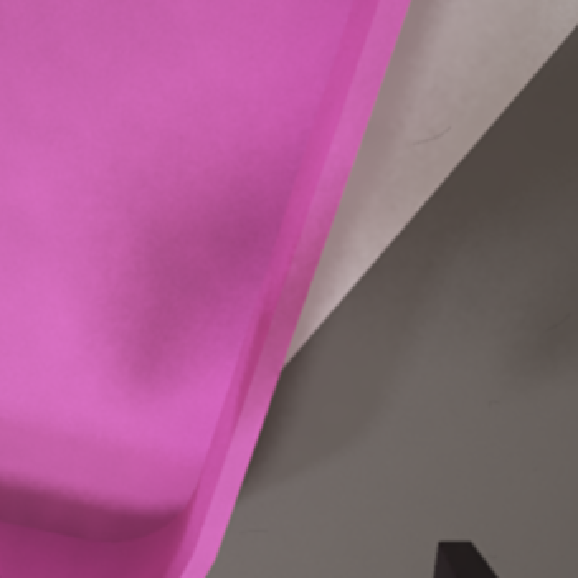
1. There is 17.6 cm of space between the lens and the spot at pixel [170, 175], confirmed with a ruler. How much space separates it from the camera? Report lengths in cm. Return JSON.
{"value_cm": 17.6}
